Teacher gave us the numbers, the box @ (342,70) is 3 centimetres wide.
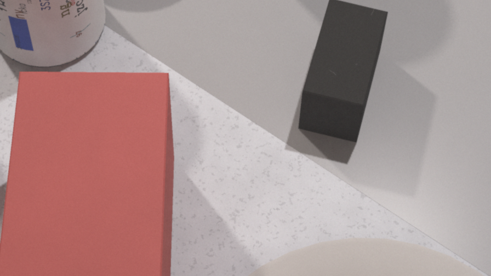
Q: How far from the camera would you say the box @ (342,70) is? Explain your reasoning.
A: Real size ≈ 3.0 cm (from the question)
Edges: (311, 62), (372, 77)
Size in pixels = √((372 - 311)² + (77 - 62)²) = 63 px
Focal length ≈ 1210 px
Distance = focal length × real size / size in pixels = 1210 × 3.0 / 63 = 57.6 cm
